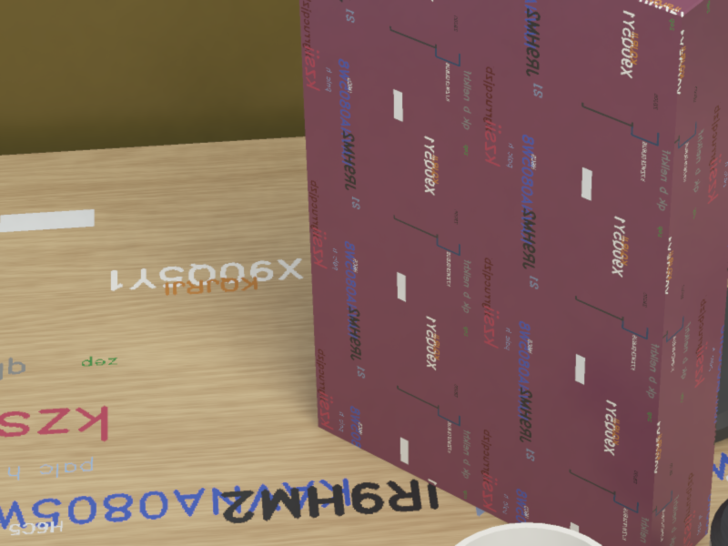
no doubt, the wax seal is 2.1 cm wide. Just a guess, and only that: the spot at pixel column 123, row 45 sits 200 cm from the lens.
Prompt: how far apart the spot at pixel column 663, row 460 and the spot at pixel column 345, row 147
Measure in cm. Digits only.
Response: 20.3

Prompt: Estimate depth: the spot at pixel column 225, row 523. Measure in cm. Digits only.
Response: 125.2

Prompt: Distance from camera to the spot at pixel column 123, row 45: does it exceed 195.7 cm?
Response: No.

